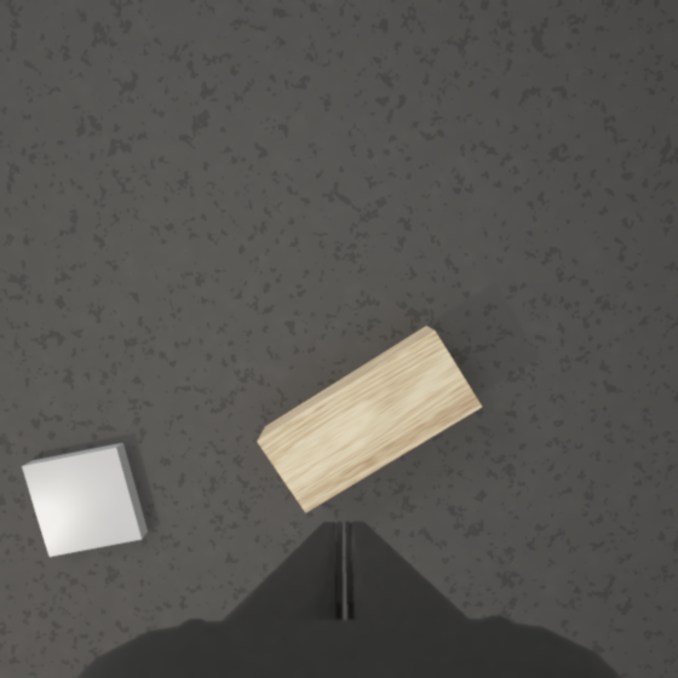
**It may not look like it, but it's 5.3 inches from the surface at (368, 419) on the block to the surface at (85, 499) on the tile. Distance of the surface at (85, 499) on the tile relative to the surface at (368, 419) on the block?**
5.3 inches

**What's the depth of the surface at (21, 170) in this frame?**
7.5 inches

